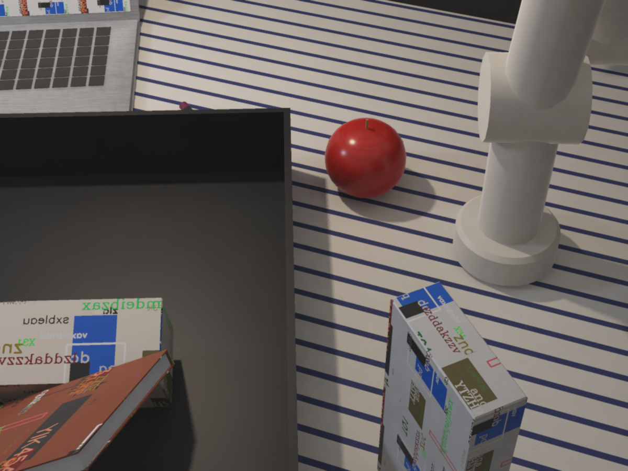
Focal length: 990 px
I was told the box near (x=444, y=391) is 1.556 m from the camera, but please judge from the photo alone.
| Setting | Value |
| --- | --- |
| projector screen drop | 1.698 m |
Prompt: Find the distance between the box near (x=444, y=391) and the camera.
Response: ~0.56 m

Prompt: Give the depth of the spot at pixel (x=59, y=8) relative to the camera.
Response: ~1.126 m

